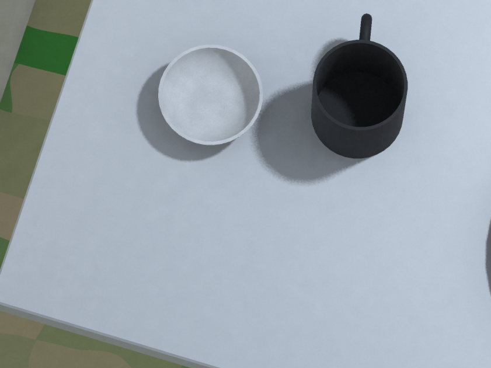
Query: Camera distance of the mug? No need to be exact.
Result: 3.1m
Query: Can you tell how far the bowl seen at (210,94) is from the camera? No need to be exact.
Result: 3.1m
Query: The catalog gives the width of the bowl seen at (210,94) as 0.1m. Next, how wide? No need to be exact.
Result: 0.1m
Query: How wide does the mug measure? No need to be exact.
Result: 0.1m
